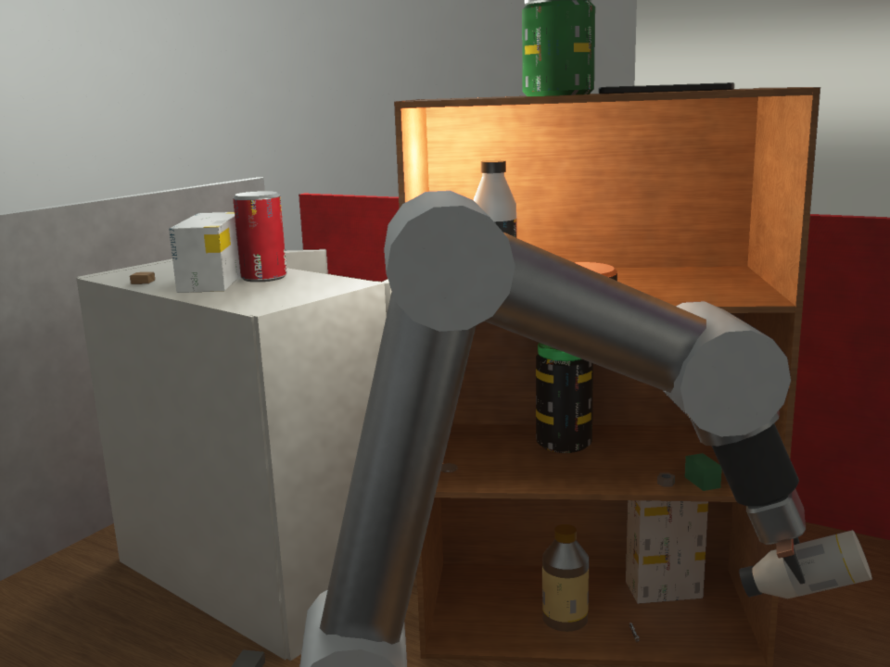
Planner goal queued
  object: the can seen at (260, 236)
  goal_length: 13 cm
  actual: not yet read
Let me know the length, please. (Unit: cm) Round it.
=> Estimated 12 cm.
